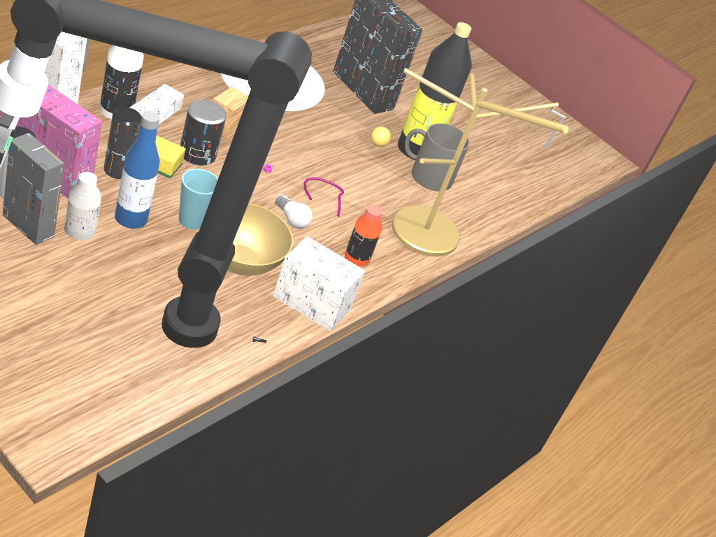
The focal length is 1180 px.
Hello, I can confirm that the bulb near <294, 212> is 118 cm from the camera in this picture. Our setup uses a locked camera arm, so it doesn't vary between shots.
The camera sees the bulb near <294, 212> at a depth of 118 cm.
